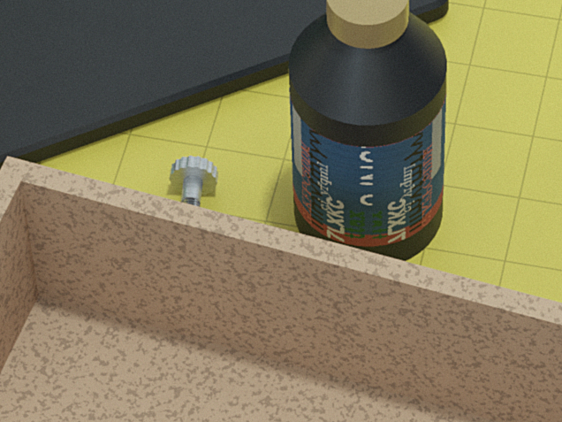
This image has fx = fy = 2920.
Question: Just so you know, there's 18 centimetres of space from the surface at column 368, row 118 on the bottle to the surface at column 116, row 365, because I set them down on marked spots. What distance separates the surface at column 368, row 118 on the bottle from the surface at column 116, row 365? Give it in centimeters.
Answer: 18 centimetres

